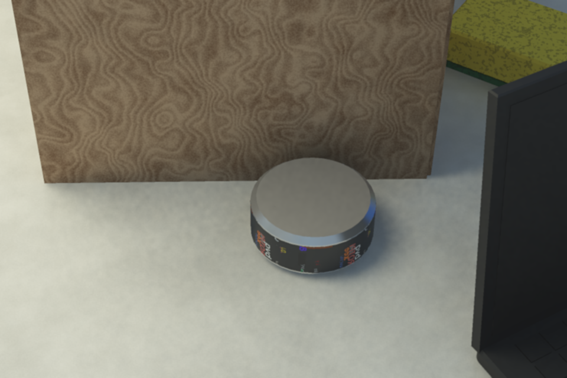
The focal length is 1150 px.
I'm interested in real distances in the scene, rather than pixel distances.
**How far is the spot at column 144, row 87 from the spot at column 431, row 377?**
26.8 cm.

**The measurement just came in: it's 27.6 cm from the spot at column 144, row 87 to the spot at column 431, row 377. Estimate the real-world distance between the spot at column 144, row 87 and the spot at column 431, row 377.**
27.6 cm.

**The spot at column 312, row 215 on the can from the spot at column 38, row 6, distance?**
22.8 cm.

